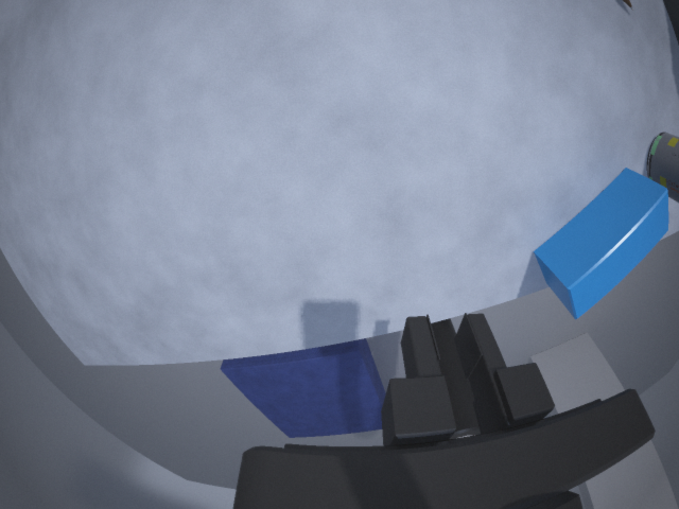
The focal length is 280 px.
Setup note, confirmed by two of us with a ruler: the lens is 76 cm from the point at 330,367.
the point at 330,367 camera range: 76 cm
